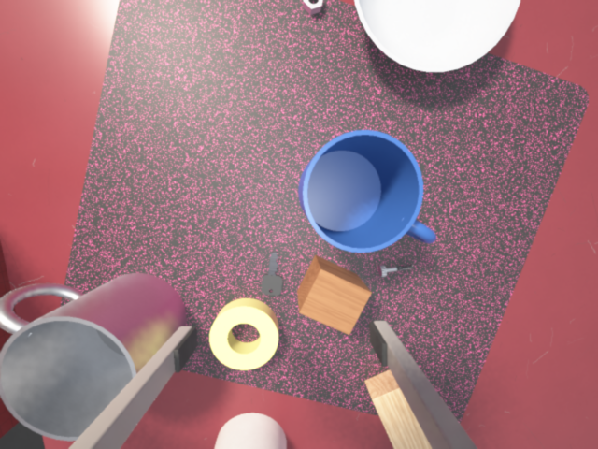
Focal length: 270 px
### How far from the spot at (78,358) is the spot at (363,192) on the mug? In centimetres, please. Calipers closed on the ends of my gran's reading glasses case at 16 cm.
30 cm.

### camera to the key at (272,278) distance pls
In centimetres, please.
27 cm.

